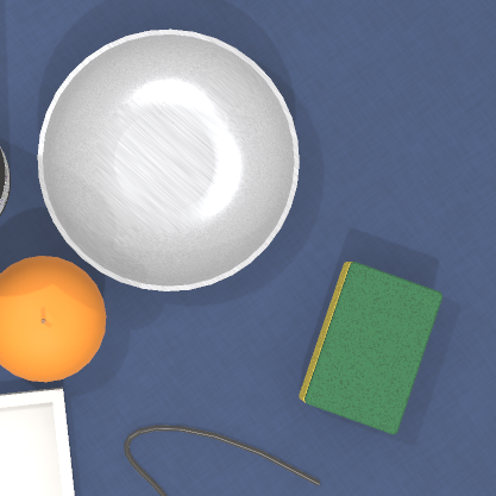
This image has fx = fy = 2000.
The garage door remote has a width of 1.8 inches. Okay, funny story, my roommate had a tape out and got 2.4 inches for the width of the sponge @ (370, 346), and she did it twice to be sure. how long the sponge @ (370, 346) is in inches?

Approximately 3.4 inches

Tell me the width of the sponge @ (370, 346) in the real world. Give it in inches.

2.4 inches

